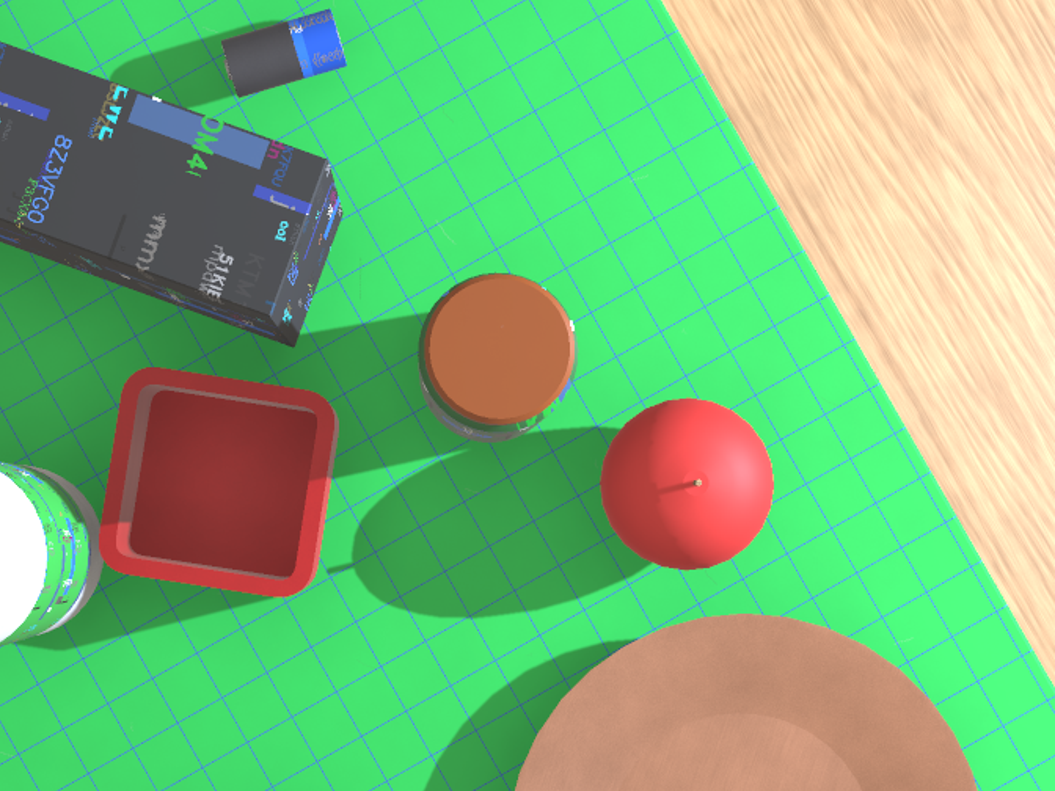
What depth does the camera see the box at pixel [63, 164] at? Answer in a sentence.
It's about 84.7 centimetres away.
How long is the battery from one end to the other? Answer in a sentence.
It's about 5 centimetres long.
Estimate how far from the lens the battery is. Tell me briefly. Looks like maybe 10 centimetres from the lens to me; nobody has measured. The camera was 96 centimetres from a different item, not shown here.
Roughly 97.5 centimetres.
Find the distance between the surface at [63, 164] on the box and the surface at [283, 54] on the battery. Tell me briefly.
About 16.2 centimetres.
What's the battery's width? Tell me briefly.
About 2.5 centimetres across.
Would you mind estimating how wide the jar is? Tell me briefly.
6 centimetres, roughly.
